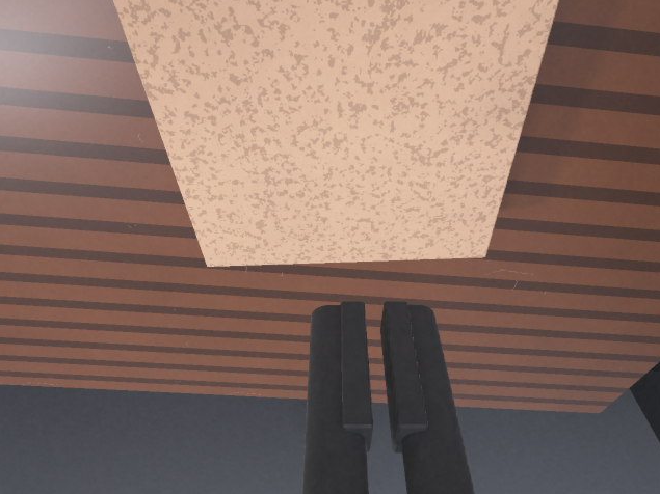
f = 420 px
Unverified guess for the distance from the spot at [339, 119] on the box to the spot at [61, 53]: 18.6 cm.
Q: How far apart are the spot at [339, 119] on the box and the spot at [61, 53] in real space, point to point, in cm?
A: 13.6 cm
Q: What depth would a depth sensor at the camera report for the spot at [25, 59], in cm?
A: 19.8 cm
